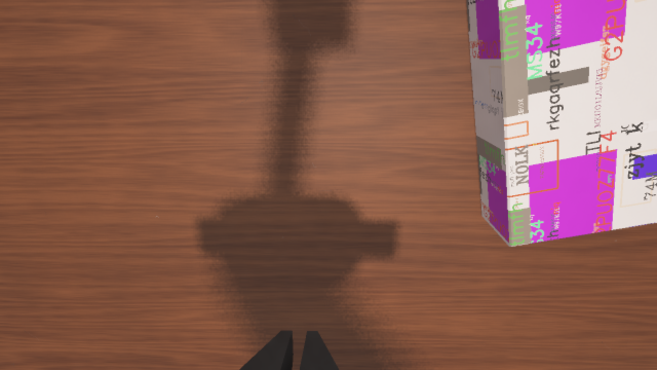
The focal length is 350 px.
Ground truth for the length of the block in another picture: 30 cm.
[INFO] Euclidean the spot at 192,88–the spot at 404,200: 13 cm.
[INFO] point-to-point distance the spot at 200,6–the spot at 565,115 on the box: 17 cm.
